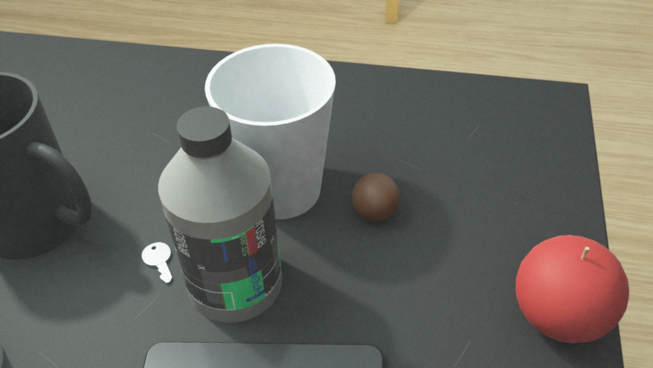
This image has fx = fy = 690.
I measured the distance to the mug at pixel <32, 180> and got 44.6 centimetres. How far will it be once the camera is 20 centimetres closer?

24.6 centimetres

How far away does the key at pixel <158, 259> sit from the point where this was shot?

Around 47.7 centimetres

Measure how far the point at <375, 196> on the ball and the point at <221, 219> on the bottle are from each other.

Around 13.8 centimetres

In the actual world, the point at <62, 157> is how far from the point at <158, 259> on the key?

Around 9.7 centimetres

